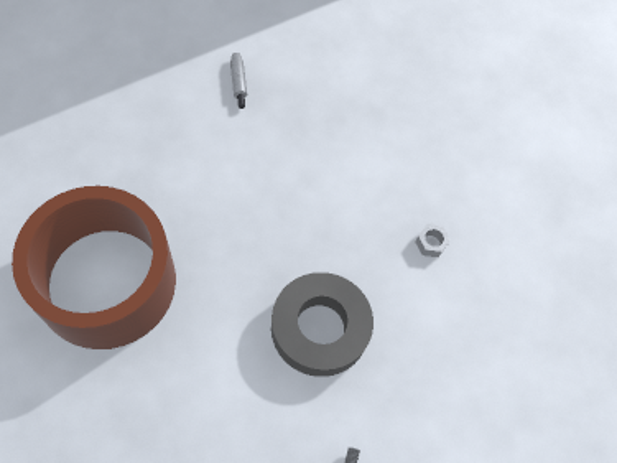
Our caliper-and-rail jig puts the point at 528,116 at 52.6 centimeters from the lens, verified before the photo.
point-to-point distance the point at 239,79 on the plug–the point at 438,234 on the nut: 18.7 centimeters
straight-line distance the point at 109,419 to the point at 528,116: 37.5 centimeters
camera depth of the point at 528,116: 52.6 centimeters
